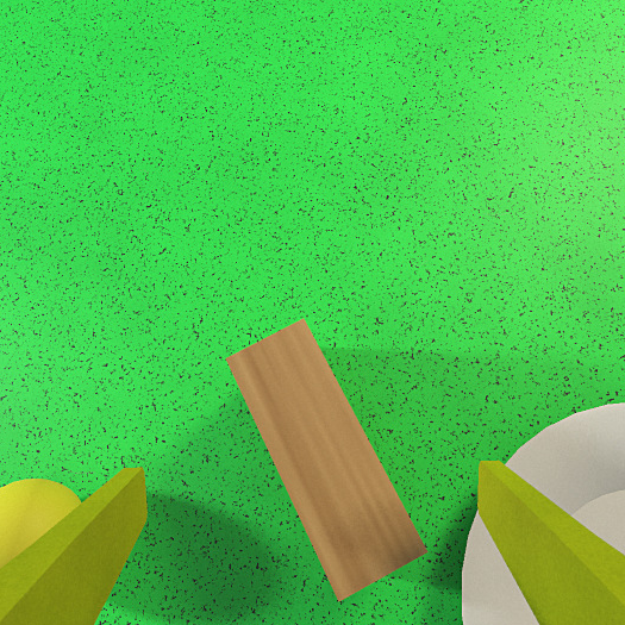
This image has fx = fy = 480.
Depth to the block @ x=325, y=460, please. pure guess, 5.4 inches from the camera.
About 6.1 inches
